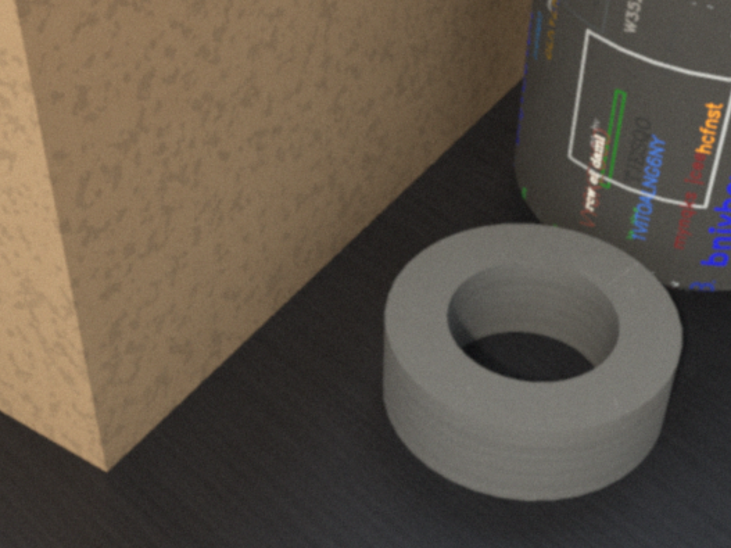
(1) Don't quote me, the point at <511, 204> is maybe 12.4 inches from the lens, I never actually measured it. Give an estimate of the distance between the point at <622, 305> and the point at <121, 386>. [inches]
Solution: 3.7 inches
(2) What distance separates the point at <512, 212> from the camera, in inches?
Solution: 11.9 inches
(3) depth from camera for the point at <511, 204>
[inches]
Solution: 11.9 inches
